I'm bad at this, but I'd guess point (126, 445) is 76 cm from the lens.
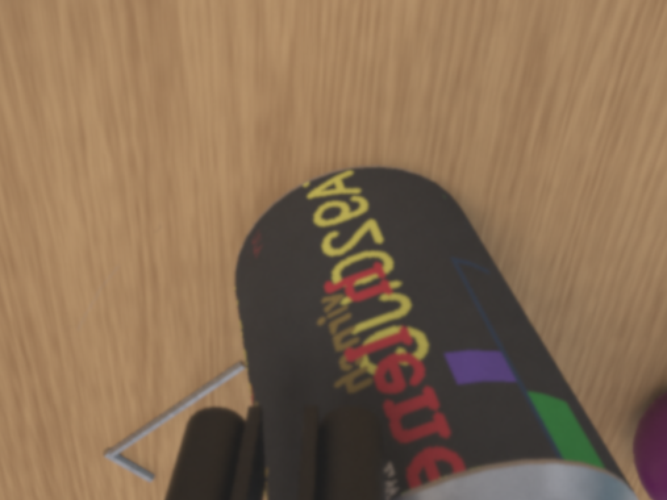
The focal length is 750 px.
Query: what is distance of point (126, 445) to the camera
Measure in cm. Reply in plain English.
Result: Point (126, 445) has a depth from the camera of 25.6 cm.
